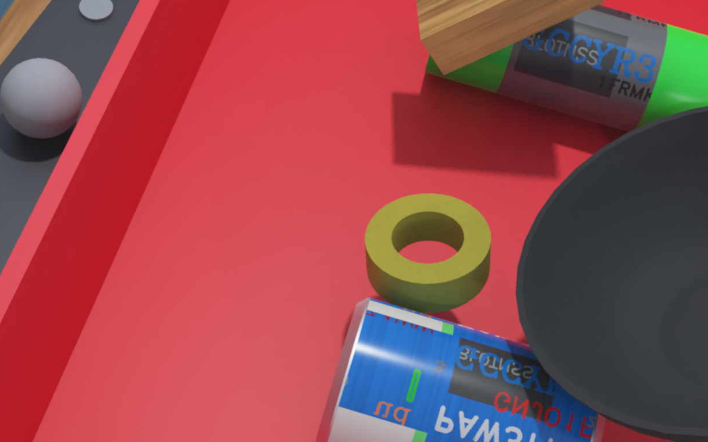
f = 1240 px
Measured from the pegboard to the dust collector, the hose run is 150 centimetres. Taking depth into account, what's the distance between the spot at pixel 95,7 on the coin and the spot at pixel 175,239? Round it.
16 centimetres
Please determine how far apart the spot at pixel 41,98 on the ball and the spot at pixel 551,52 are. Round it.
26 centimetres
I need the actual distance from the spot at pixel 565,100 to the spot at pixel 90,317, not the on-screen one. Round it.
27 centimetres
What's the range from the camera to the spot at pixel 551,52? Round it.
63 centimetres
